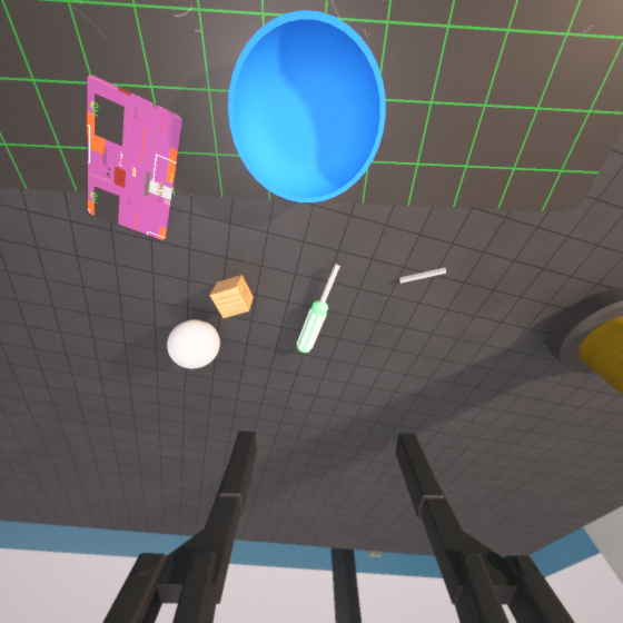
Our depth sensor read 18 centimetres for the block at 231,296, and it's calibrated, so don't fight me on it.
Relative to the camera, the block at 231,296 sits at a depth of 18 centimetres.
